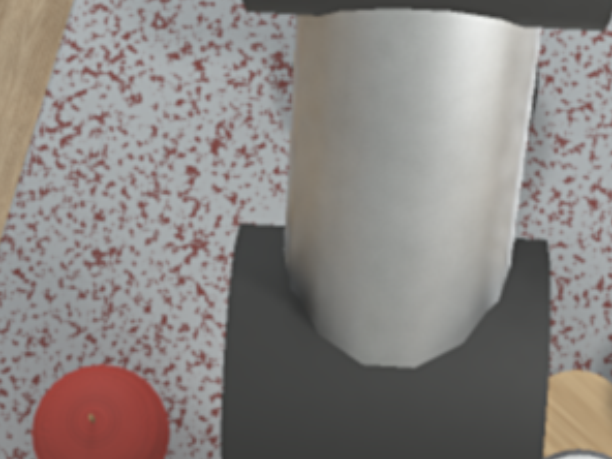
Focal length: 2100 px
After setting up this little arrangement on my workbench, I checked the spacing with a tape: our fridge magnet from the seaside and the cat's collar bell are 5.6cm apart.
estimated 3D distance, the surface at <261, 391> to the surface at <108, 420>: 37.6cm
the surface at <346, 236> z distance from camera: 72.2cm
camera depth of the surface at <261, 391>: 75cm
